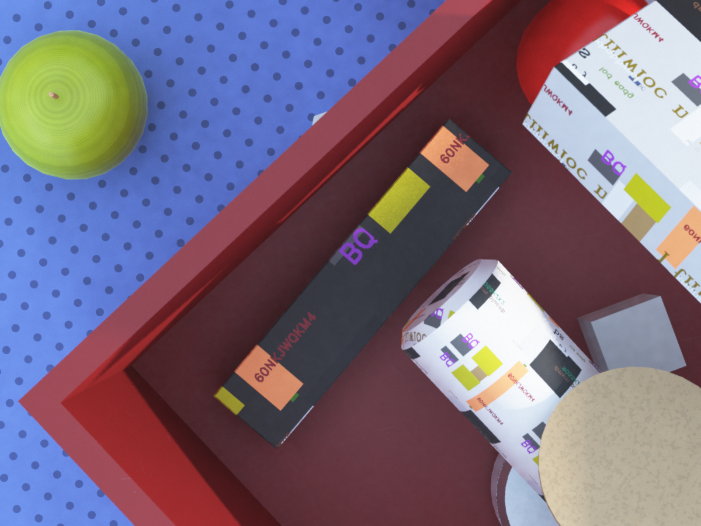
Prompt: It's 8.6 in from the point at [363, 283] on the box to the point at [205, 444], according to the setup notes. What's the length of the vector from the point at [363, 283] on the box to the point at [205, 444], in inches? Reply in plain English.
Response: I get 8.6 in.

